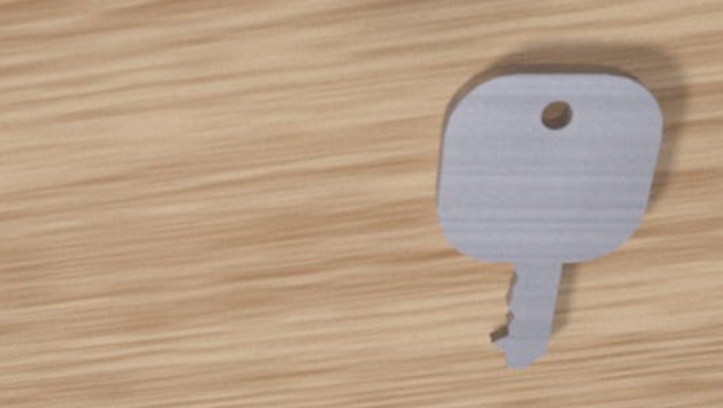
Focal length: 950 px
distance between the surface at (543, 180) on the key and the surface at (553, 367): 0.035 metres.
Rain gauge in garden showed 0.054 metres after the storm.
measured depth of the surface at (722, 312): 0.141 metres.
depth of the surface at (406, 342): 0.141 metres.
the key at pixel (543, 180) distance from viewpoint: 0.124 metres.
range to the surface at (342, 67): 0.118 metres.
